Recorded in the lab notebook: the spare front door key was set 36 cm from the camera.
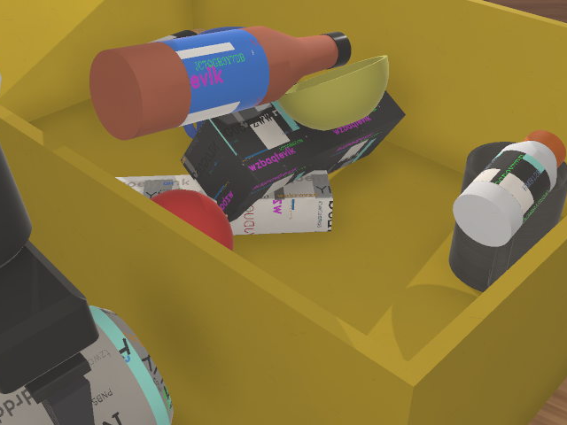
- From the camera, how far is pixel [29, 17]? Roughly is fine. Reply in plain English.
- I'd estimate 74 cm.
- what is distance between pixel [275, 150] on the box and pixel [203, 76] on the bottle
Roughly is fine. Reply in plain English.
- ~12 cm
